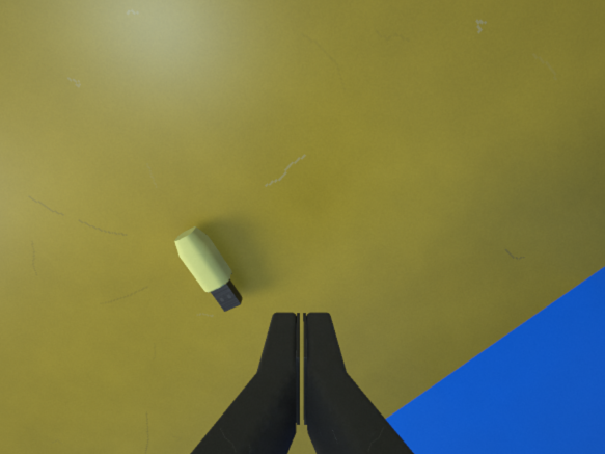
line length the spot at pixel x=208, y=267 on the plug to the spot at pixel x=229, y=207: 2.5 cm
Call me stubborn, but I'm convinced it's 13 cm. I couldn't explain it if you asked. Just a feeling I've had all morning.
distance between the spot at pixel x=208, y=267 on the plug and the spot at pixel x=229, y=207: 2.5 cm
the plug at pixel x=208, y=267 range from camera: 13.9 cm
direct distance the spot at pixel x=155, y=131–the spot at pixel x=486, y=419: 17.3 cm
